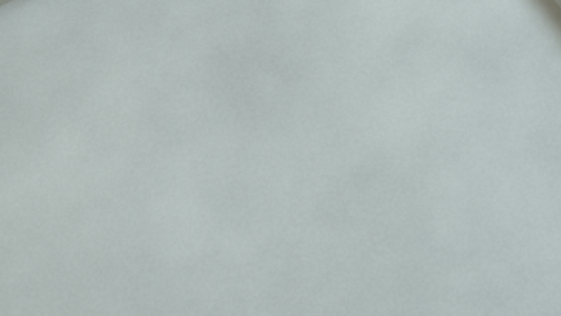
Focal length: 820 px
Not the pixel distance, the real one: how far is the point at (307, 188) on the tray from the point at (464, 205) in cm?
approximately 3.9 cm
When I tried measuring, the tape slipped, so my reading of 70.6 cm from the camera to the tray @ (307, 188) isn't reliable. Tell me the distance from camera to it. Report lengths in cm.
approximately 20.3 cm
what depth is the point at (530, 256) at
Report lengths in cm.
approximately 18.8 cm
